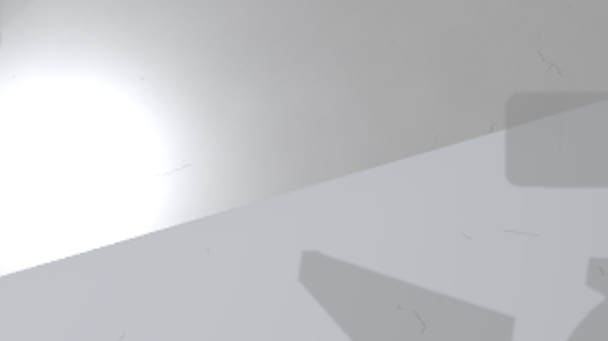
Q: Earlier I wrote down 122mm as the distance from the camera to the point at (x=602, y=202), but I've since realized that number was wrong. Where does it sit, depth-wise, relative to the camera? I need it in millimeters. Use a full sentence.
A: The point at (x=602, y=202) sits 234mm from the camera.
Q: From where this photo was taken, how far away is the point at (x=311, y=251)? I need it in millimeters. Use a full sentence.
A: The depth of the point at (x=311, y=251) is 229mm.
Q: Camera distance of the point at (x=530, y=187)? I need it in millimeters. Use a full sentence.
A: The point at (x=530, y=187) is at a depth of 232mm.
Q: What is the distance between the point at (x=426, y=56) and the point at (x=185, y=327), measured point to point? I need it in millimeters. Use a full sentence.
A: From the point at (x=426, y=56) to the point at (x=185, y=327) it is 129mm.
